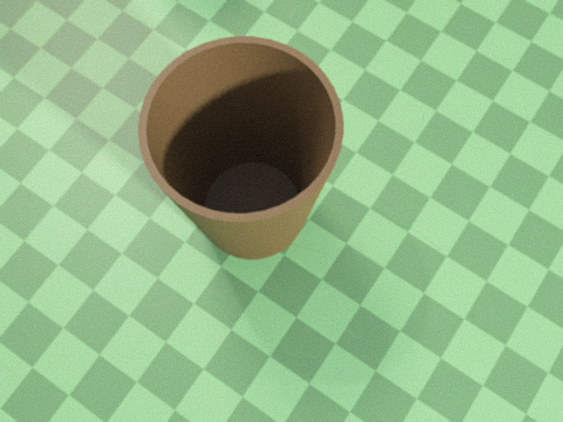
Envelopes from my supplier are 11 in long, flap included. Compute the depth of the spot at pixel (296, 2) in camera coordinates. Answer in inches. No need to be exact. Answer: 14 in
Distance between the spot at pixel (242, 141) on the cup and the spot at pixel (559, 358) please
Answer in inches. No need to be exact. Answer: 7 in
